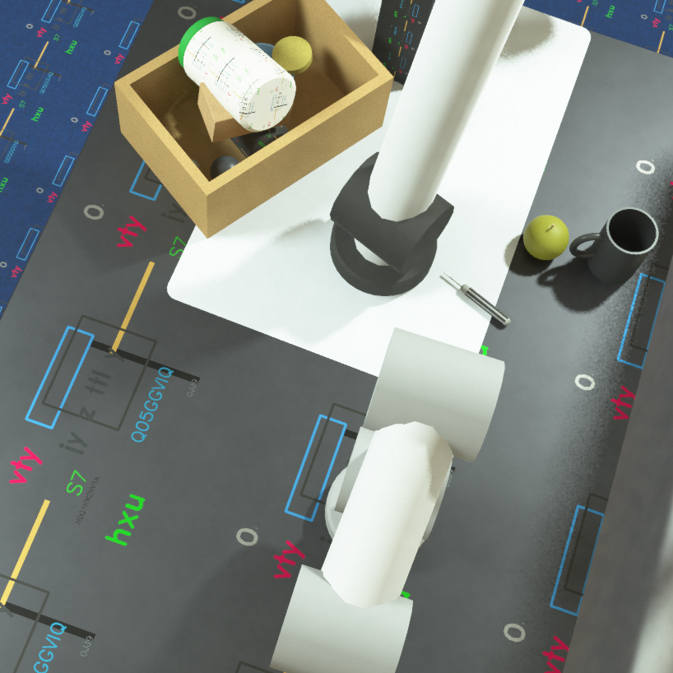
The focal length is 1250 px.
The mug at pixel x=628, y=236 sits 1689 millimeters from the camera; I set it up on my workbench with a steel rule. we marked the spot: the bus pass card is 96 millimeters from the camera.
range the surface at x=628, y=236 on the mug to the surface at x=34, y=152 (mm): 1300
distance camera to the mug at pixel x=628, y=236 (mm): 1689
